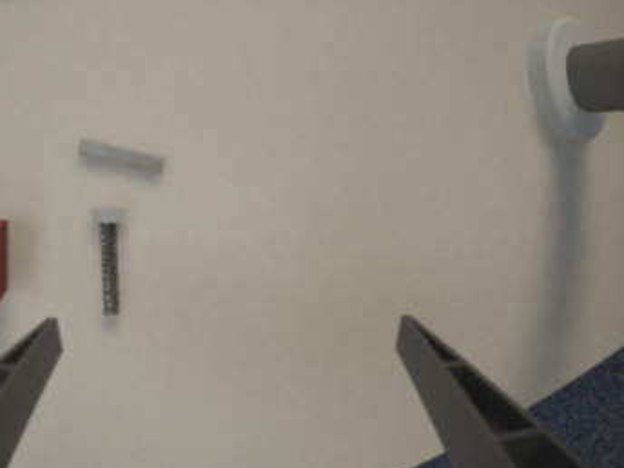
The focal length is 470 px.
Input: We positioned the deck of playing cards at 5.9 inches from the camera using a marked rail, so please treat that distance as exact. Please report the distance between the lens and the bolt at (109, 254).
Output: 7.2 inches
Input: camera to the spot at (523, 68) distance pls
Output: 11.6 inches
